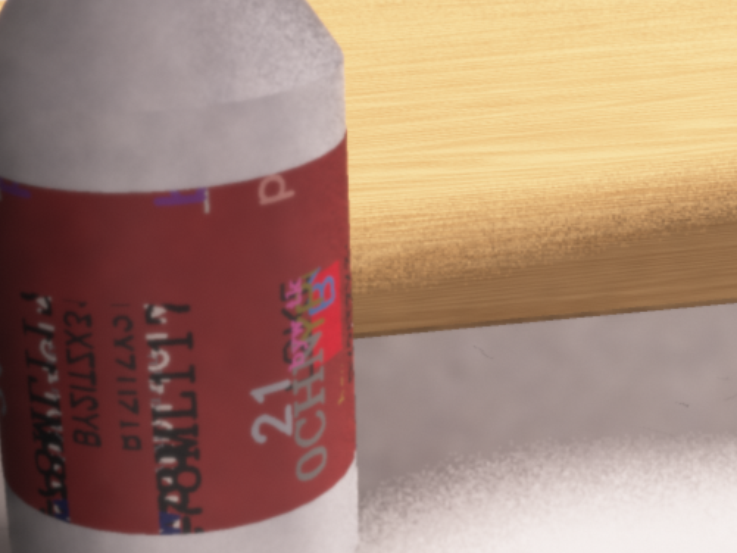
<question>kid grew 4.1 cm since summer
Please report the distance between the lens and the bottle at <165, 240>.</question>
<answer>It's about 23 cm away.</answer>
